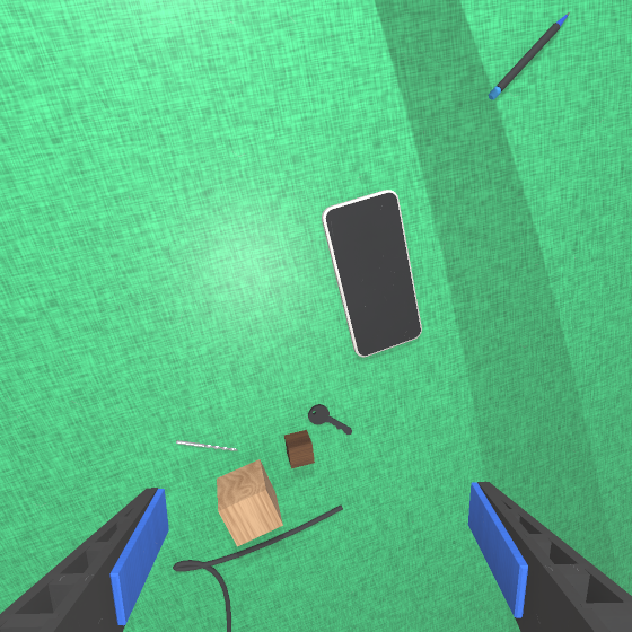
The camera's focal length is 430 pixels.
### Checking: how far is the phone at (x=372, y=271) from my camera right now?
0.386 m

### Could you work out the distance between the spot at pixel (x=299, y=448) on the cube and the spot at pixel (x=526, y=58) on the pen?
0.399 m

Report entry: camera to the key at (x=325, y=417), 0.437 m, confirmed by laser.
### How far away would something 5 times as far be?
2.185 m

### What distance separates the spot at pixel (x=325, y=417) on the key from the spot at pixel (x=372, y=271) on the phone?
0.156 m

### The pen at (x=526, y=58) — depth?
0.375 m

